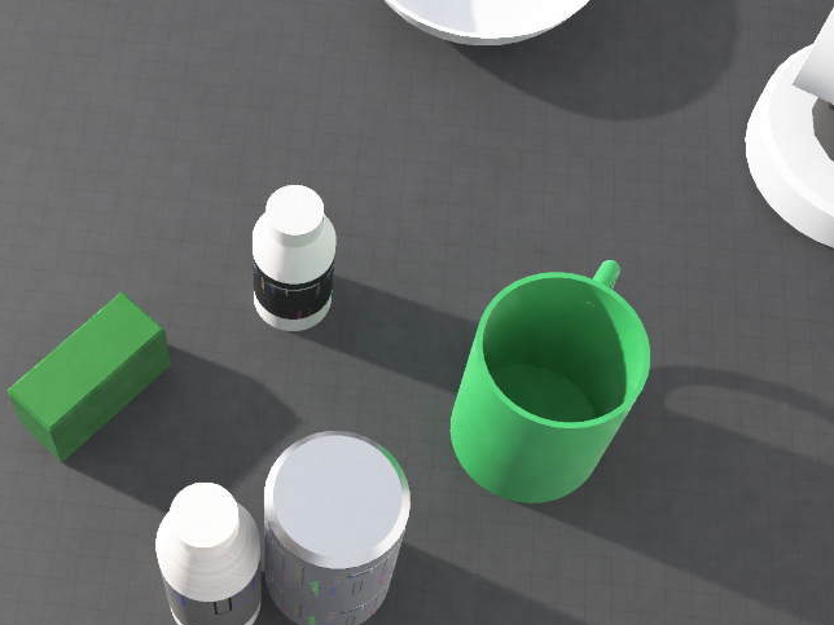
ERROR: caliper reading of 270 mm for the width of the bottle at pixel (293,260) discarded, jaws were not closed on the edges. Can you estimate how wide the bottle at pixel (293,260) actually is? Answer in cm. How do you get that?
Distance: about 72.3 cm
Edge pixels: (253, 258), (334, 258)
Size in pixels = 334 - 253 = 81 px
Focal length: about 1360 px
Real size = distance * size in pixels / focal length = 72.3 * 81 / 1360 = 4.3 cm
